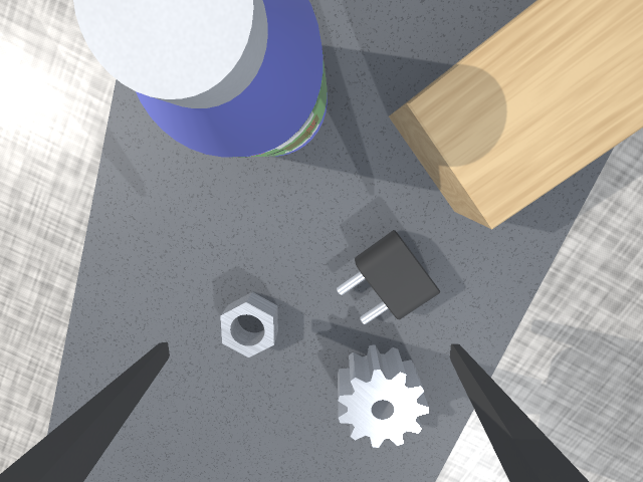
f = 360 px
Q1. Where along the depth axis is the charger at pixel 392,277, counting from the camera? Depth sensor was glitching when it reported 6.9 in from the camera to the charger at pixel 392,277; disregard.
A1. 6.3 in

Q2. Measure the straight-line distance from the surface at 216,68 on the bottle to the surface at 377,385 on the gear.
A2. 6 in

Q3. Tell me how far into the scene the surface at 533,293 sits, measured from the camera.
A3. 7 in

